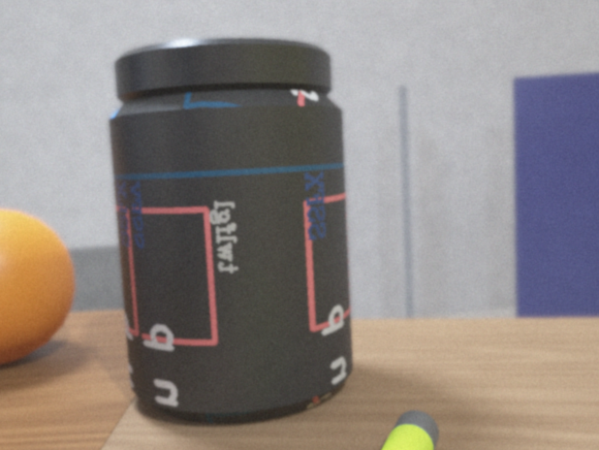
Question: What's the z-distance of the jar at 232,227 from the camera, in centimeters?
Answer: 18.3

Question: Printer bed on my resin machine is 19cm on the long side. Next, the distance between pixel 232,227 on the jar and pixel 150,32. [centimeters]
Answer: 345.2

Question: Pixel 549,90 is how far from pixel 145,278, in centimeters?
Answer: 284.6

